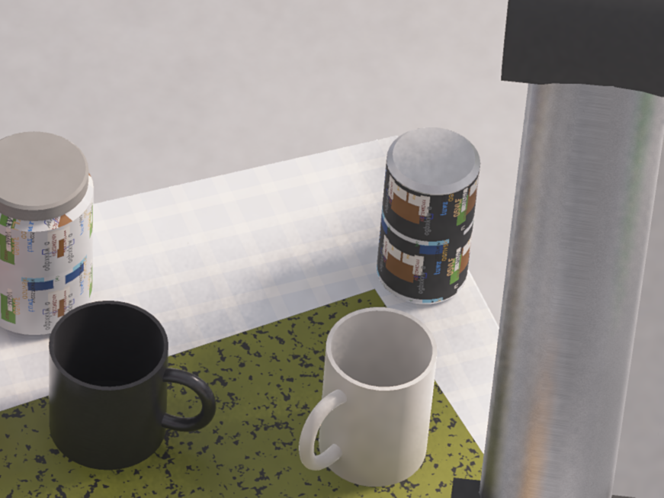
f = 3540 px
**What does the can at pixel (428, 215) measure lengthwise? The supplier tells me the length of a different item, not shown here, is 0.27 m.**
0.13 m

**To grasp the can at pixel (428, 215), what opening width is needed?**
0.06 m

